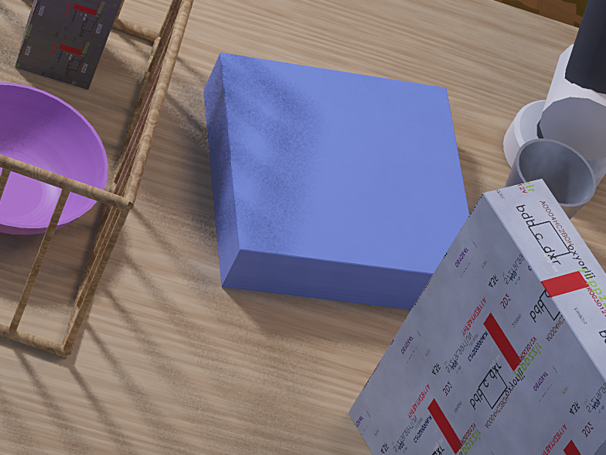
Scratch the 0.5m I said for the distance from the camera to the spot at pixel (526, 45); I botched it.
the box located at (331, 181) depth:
1.92m
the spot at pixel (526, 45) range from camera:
2.21m
